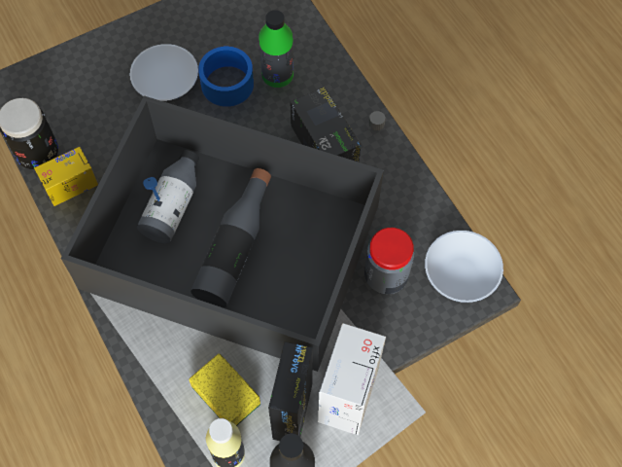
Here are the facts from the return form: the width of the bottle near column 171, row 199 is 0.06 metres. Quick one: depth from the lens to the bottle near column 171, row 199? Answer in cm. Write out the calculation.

Real span ~ 6.0 cm (given)
Edges: (155, 188), (188, 203)
Apparent span = sqrt((188 - 155)**2 + (203 - 188)**2) = 36 px
Focal length ~ 950 px
Distance from the camera = focal length * real span / apparent span = 950 * 6.0 / 36 = 158.3 cm
